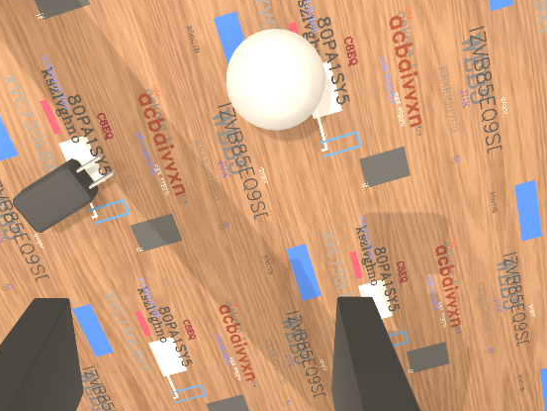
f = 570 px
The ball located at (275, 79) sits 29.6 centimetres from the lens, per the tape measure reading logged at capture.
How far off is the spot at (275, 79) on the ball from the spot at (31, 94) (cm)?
Approx. 16 centimetres.
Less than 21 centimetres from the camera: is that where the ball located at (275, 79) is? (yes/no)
No.
